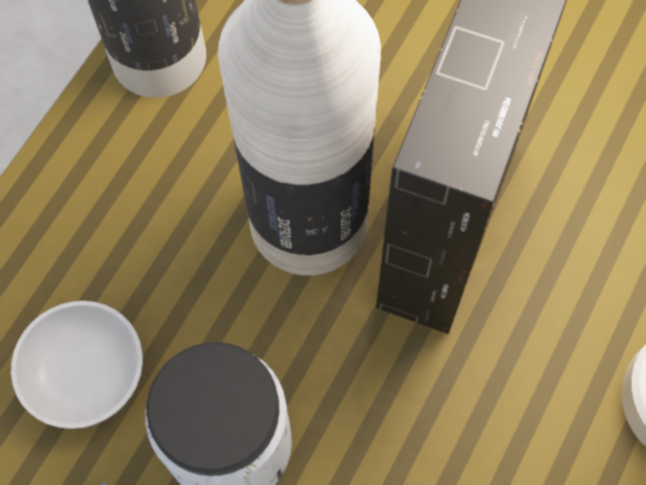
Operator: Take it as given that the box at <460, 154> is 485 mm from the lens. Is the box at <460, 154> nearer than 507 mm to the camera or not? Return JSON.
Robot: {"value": true}
